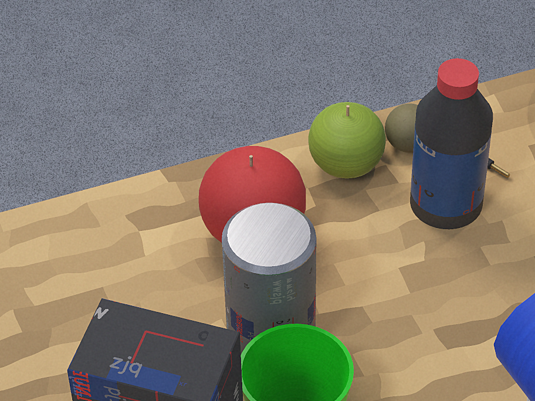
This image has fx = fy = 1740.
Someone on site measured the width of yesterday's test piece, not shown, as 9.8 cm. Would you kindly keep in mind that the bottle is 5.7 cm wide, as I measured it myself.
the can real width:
6.5 cm
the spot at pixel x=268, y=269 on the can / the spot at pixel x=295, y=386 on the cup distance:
10.7 cm
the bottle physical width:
5.7 cm
